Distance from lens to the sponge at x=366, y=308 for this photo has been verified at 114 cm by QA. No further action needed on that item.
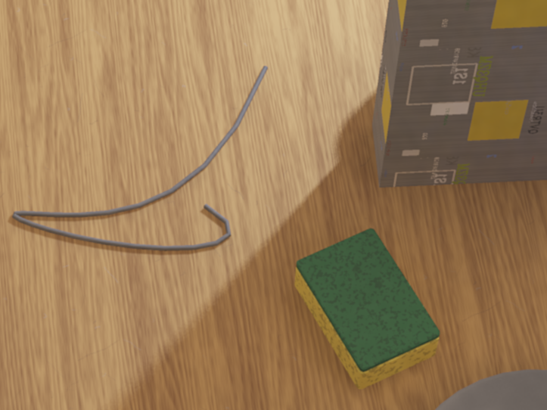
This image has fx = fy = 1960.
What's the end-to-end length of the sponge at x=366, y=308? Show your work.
Depth: about 114.0 cm (as stated)
Endpoints: (329, 246), (404, 369)
Size in the image = sqrt((404 - 329)^2 + (369 - 246)^2) = 144 px
True size = depth * size in the image / focal length = 114.0 * 144 / 1960 = 8.4 cm
